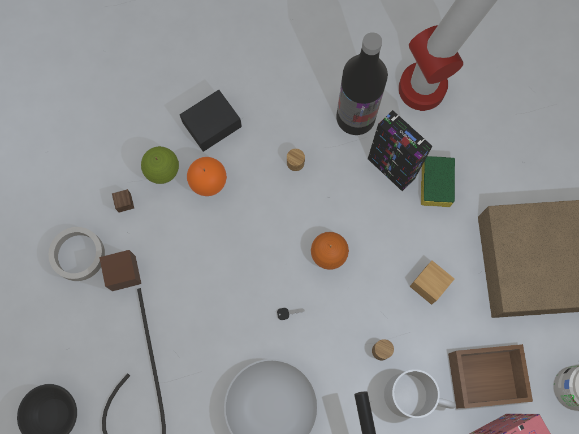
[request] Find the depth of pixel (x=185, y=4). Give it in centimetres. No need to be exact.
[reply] 148
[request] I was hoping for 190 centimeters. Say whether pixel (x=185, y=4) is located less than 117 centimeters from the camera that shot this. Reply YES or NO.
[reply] NO
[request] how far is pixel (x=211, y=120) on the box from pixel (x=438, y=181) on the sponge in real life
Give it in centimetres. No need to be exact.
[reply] 44
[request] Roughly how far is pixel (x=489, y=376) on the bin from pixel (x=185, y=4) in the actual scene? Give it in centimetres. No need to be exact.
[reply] 93
